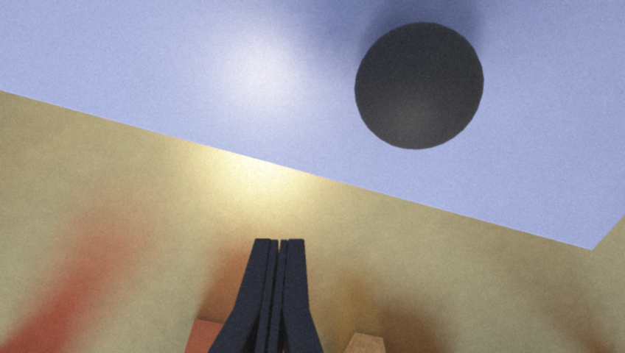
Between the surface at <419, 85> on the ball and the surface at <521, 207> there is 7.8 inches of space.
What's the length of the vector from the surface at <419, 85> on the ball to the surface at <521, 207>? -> 7.8 inches
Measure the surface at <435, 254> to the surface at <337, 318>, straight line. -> 19.1 inches
